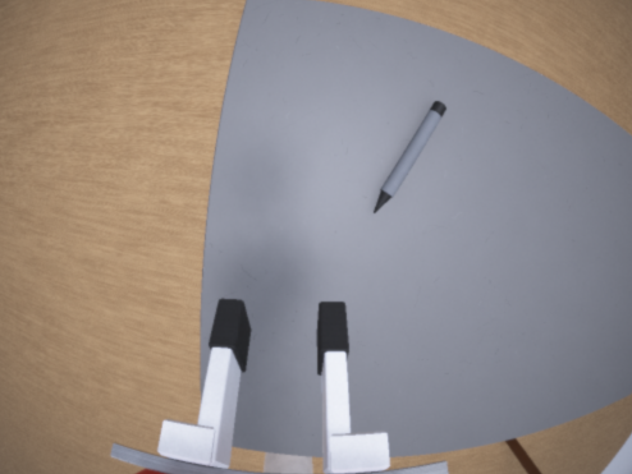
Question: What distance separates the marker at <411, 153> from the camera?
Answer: 28.5 cm

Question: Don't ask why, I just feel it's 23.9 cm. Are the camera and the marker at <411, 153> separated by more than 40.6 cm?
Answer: No

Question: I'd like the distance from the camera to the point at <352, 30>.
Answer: 27 cm

